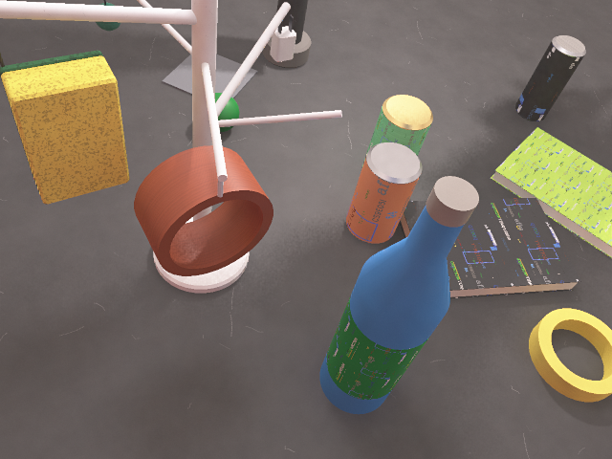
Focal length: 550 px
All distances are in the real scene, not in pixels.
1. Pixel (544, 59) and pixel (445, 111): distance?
165 mm
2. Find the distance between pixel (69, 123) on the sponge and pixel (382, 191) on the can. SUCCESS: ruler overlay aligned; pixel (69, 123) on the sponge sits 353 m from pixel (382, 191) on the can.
It looks closer to 353 mm, so I'd double-check that 353 m.
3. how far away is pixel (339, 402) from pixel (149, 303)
233 mm
